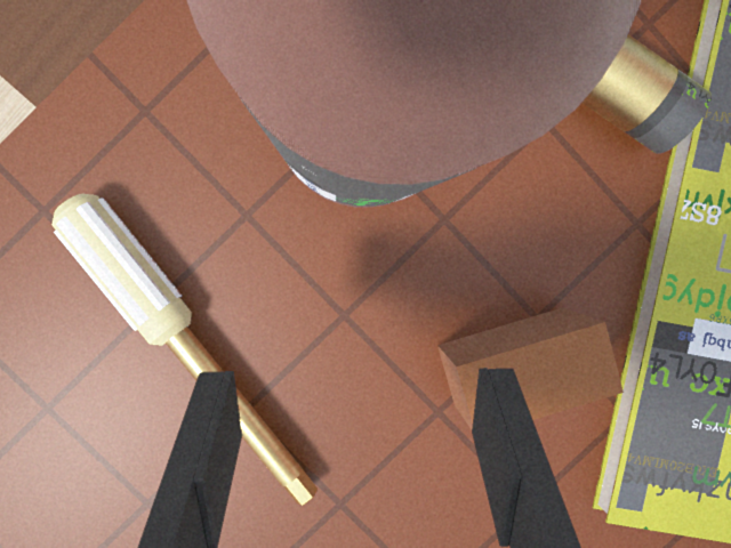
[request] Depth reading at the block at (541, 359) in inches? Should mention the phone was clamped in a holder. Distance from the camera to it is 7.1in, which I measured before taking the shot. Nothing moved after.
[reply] 7.1
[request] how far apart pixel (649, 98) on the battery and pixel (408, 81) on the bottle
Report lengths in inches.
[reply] 6.1
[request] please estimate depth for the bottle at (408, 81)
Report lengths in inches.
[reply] 2.4
